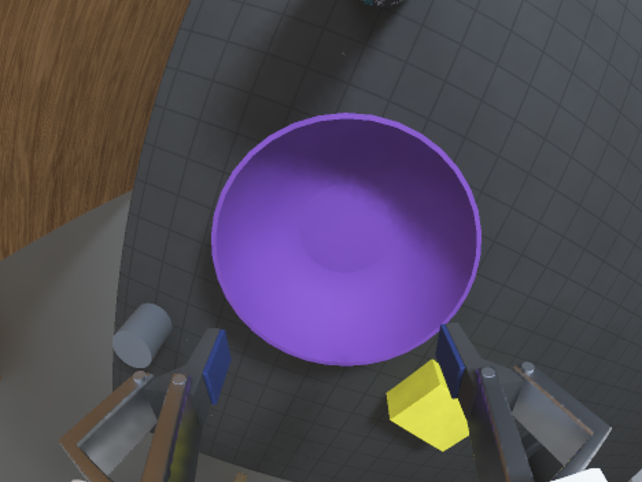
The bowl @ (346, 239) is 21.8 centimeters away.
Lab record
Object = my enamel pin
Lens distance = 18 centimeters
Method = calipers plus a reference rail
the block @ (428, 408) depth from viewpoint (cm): 23.1
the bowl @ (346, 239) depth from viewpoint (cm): 21.8
